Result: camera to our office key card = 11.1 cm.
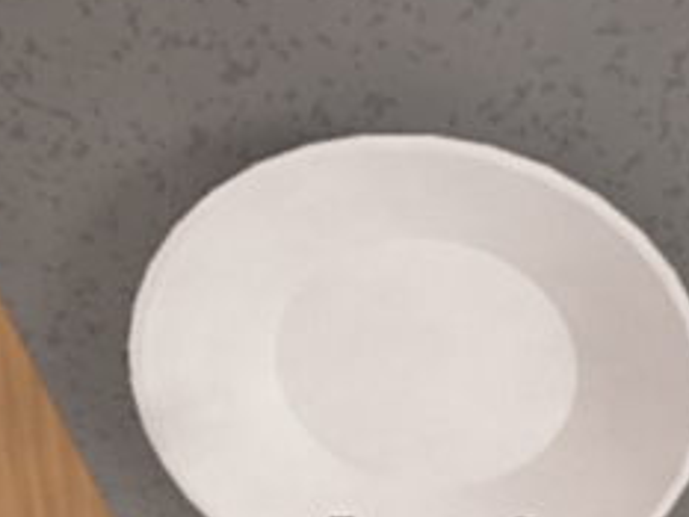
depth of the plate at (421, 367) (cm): 23.9
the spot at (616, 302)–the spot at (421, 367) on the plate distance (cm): 5.7
